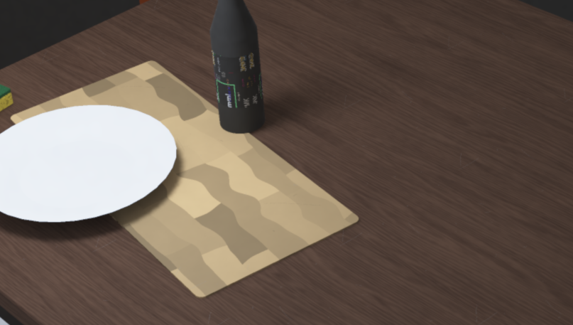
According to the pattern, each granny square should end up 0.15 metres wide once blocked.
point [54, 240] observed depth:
1.68 metres
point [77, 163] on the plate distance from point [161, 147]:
0.11 metres
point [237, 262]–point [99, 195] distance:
0.22 metres
